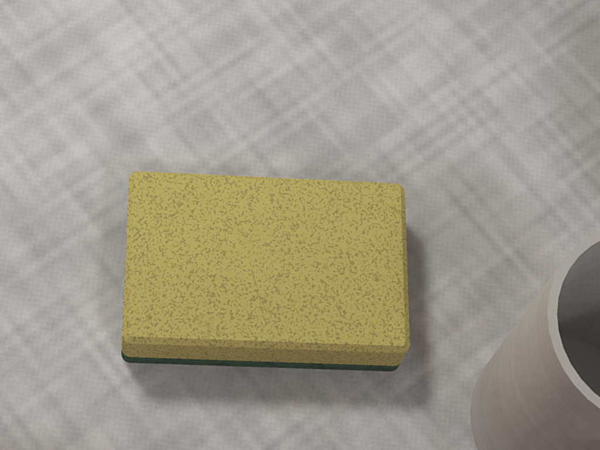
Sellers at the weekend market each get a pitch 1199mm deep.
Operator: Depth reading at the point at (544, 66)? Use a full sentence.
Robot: The point at (544, 66) sits 650mm from the camera.
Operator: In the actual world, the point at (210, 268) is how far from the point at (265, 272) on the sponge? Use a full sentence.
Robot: Taking depth into account, the point at (265, 272) on the sponge and the point at (210, 268) are 20mm apart.
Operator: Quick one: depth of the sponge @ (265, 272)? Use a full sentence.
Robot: The sponge @ (265, 272) has a depth from the camera of 573mm.
